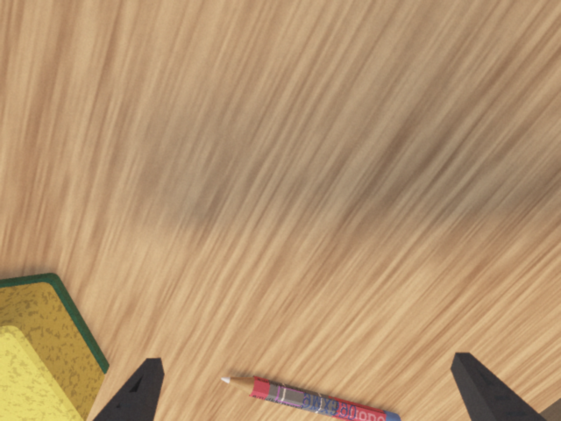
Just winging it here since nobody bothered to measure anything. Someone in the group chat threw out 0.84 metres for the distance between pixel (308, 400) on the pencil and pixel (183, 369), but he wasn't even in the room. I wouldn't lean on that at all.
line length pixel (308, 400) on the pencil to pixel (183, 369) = 0.074 metres
